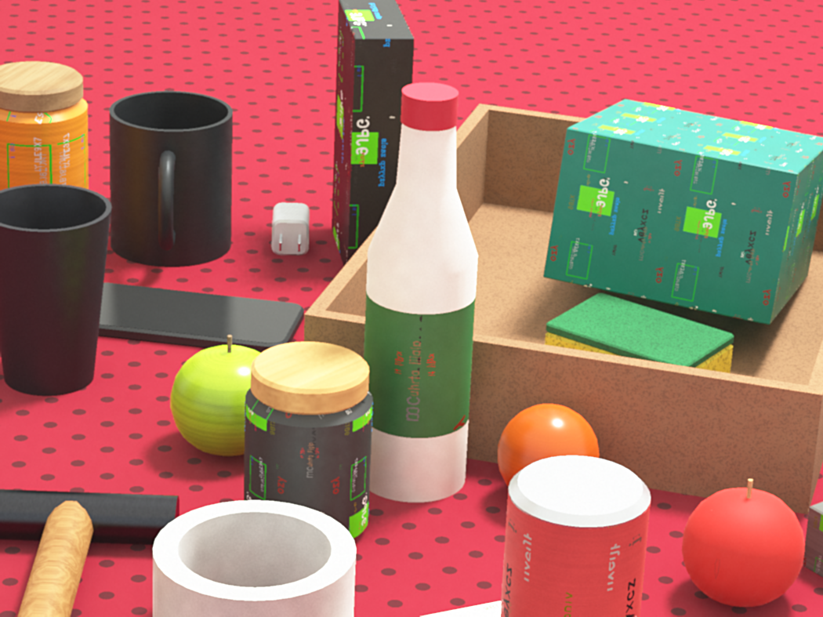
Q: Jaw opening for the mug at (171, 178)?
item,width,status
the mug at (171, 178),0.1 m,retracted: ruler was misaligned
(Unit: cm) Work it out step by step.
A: Distance ≈ 163.0 cm
Edges: (110, 179), (231, 179)
Size in the image = 231 − 110 = 121 px
Focal length ≈ 2430 px
Actual size = distance × size in the image / focal length = 163.0 × 121 / 2430 = 8.1 cm
